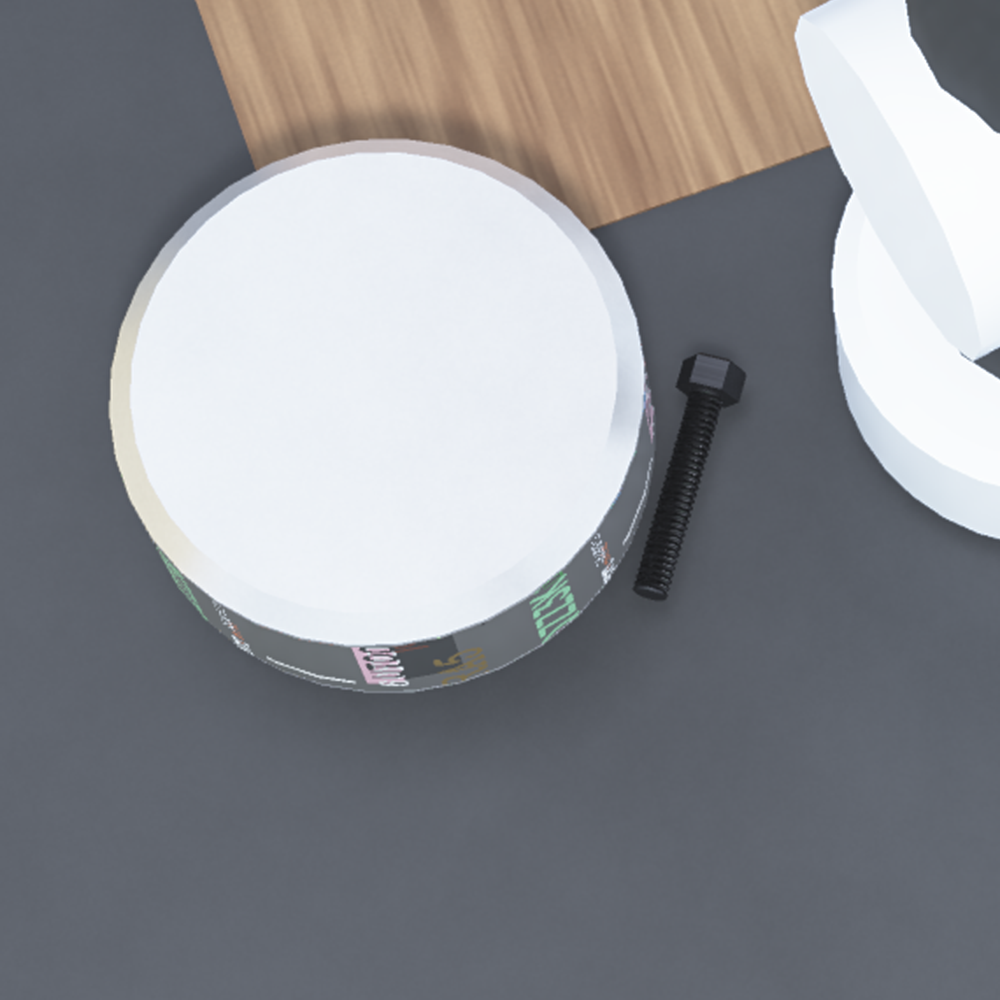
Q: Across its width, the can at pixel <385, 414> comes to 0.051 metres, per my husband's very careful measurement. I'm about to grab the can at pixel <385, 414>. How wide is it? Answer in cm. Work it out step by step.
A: Real size = 5.1 cm, as given
So the width is 5.1 cm.
